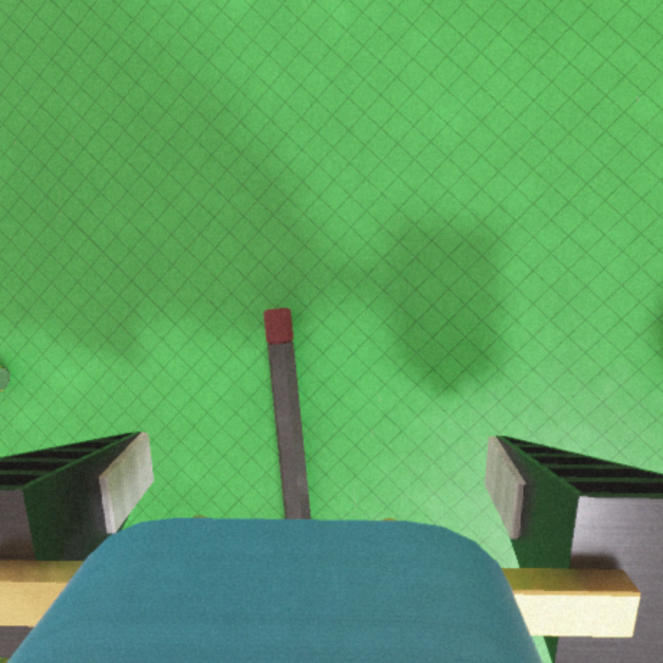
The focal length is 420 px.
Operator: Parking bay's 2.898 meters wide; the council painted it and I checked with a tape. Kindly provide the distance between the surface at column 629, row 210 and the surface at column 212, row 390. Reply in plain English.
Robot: My estimate is 0.165 meters.
